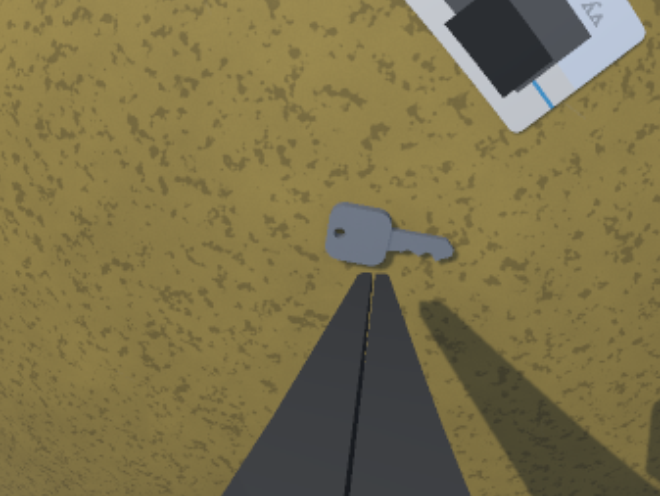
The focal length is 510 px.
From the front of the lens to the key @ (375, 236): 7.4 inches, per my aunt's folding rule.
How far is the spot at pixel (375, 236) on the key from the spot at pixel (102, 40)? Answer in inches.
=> 5 inches.
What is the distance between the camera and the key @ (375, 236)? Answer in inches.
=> 7.4 inches.
